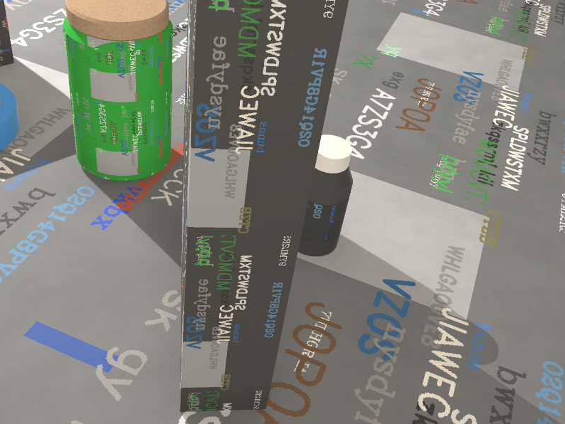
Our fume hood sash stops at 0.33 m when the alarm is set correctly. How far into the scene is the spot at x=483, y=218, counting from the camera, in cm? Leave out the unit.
58
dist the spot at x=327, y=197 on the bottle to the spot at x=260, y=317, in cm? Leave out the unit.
15.3
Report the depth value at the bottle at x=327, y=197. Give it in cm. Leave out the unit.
47.4
